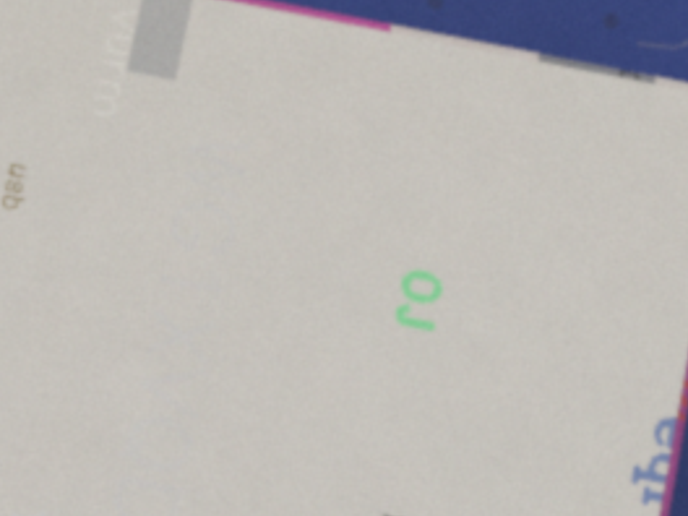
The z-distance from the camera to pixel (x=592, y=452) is 0.22 m.
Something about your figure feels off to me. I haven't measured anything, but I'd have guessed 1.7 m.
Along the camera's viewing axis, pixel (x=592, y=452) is 0.22 m out.
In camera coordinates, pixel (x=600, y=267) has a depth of 0.22 m.
